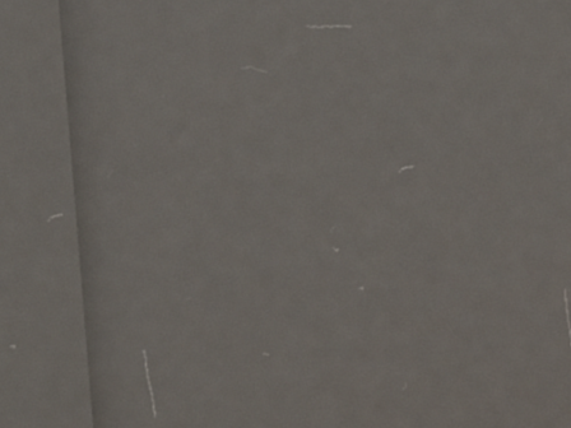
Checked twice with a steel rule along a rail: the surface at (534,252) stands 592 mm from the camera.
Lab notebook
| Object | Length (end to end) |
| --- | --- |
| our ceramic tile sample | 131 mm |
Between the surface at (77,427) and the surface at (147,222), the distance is 44 mm.
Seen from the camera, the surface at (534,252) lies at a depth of 592 mm.
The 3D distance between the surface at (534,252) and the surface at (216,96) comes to 82 mm.
